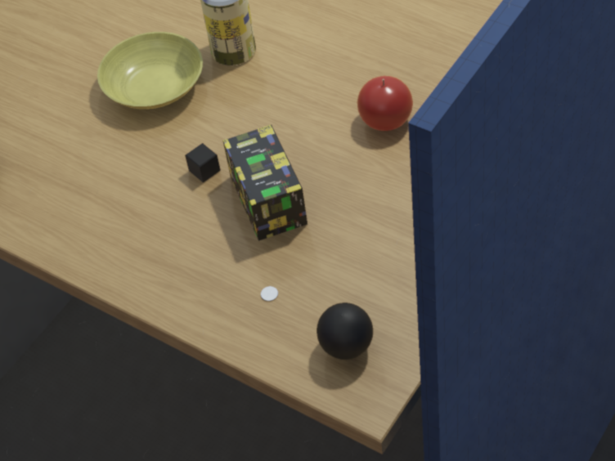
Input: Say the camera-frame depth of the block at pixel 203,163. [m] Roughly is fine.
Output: 1.7 meters
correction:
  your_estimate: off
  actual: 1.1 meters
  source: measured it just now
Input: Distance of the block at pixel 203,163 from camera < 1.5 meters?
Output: yes
